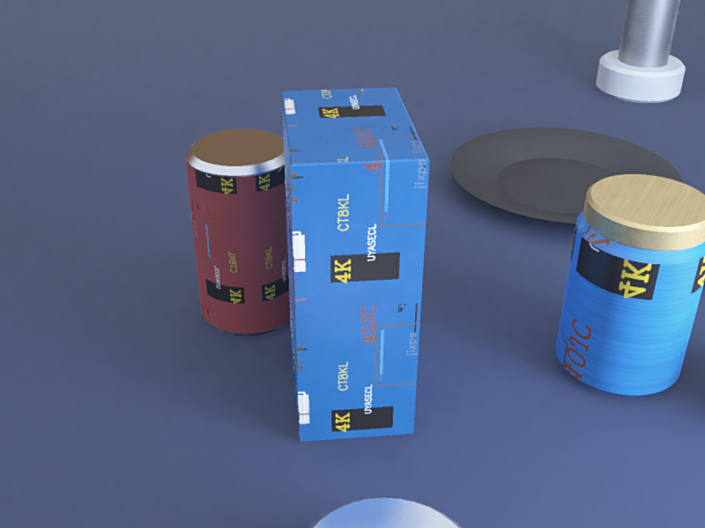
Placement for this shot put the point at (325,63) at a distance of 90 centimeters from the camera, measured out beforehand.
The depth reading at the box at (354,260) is 36 centimeters.
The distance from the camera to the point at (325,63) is 90 centimeters.
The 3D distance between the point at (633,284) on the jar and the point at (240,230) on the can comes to 20 centimeters.
